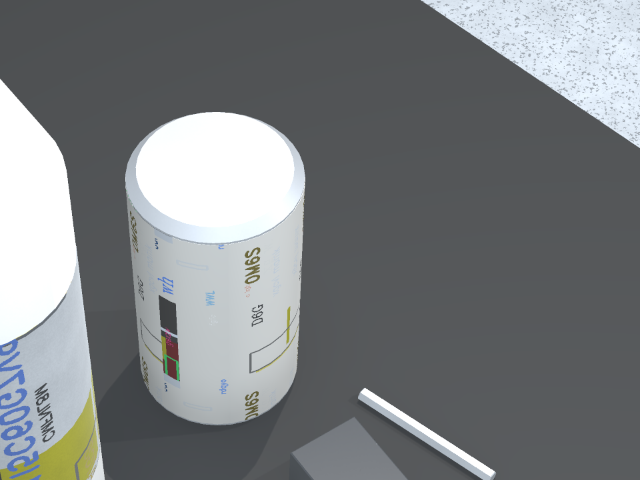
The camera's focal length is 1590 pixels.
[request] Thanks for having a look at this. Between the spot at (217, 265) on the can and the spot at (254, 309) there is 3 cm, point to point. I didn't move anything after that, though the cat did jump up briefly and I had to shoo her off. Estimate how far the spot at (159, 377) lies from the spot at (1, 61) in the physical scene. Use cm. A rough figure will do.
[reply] 21 cm
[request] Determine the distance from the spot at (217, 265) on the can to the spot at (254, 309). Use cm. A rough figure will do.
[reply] 3 cm
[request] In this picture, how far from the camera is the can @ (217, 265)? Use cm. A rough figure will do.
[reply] 52 cm
